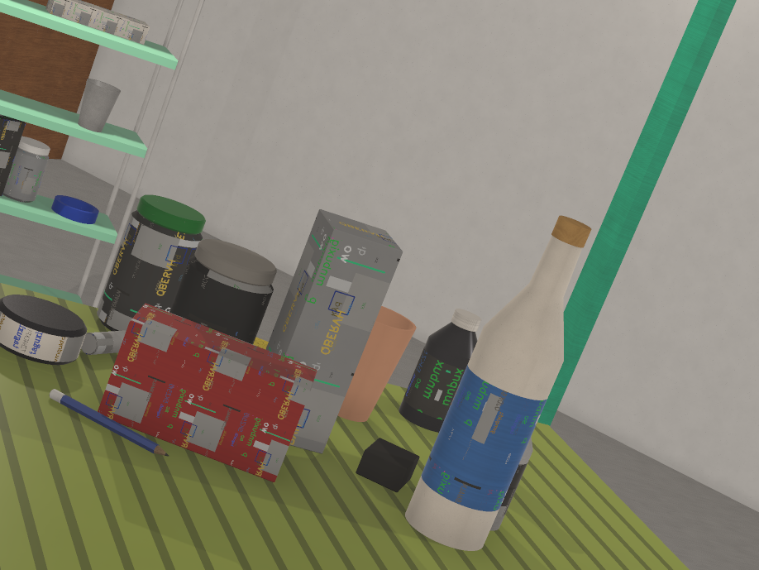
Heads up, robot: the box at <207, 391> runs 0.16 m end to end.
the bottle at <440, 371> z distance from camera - 1.65 m.
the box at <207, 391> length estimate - 0.16 m.
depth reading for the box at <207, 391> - 1.34 m.
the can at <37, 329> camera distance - 1.4 m.
